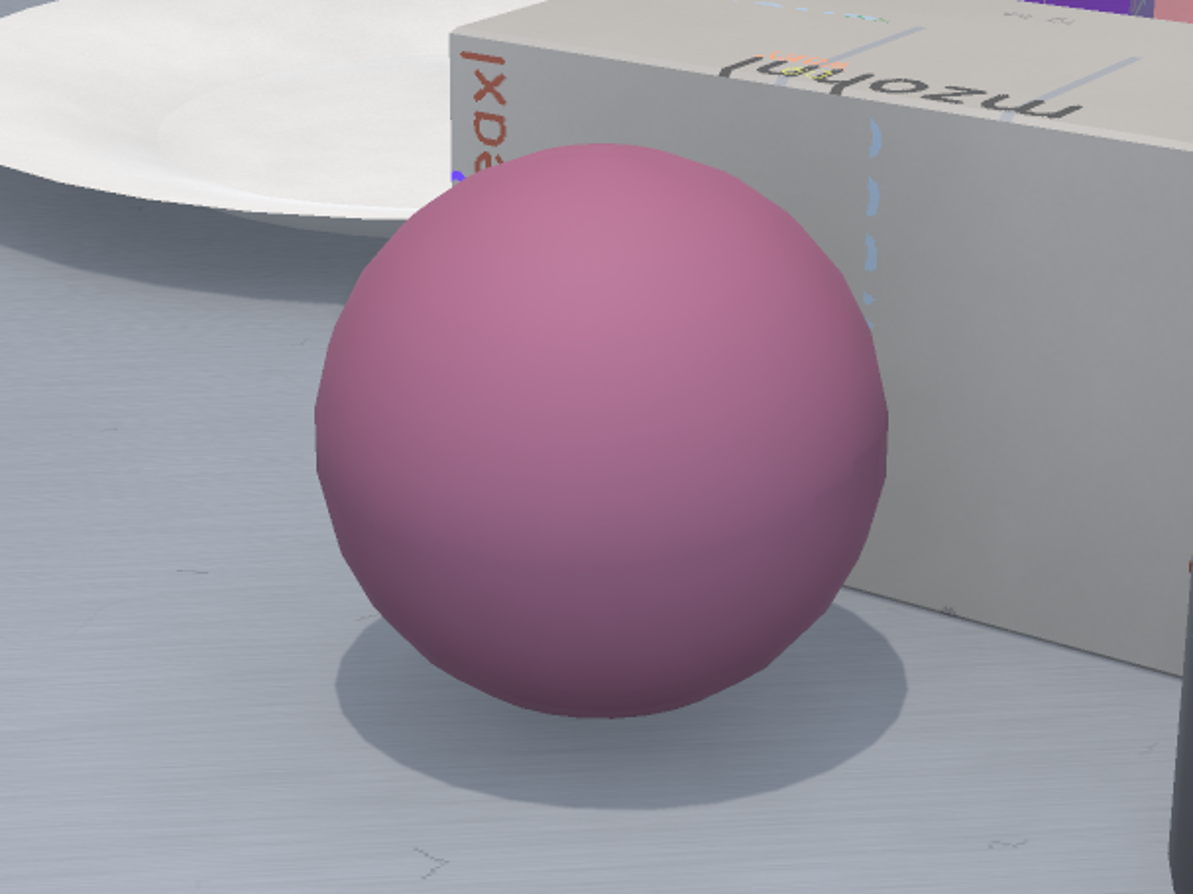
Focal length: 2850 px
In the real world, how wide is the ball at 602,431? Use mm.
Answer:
about 65 millimetres
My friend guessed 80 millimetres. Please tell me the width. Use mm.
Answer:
about 65 millimetres
